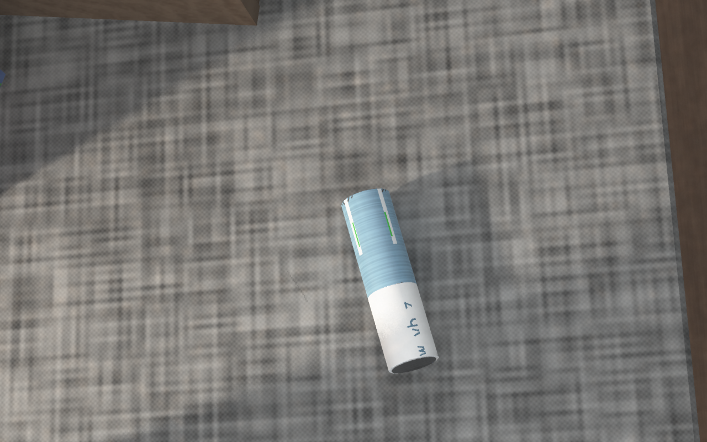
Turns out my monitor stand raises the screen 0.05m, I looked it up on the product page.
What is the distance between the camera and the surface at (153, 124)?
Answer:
0.577m.
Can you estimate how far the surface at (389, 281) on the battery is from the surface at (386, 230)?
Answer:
0.019m.
